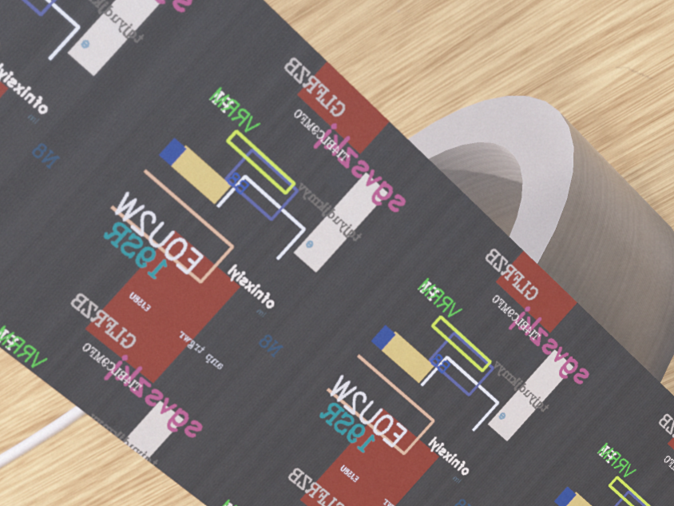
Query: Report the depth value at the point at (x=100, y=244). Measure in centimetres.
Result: 28.2 cm
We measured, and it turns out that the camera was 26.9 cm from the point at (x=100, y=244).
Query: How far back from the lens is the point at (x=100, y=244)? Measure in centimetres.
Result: 26.9 cm
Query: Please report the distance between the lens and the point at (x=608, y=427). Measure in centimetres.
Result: 30.8 cm
